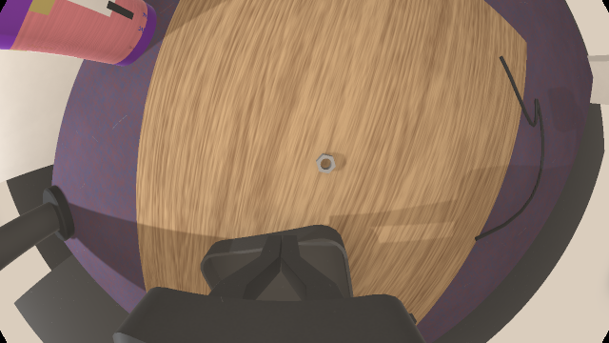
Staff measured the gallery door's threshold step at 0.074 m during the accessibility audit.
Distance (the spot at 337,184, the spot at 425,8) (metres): 0.18
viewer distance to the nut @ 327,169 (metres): 0.157
